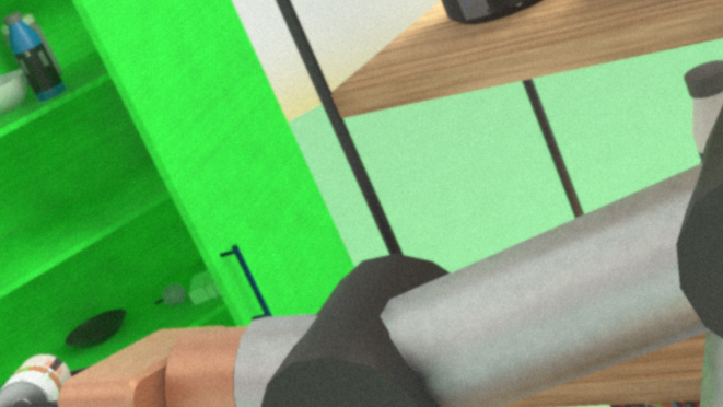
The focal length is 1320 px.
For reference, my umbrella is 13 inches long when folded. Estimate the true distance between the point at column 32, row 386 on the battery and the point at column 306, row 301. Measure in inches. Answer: 62 inches.
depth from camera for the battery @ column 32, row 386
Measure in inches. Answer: 31 inches.
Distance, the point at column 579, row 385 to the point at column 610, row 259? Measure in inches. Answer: 9 inches.
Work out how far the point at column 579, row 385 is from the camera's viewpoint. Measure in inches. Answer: 32 inches.
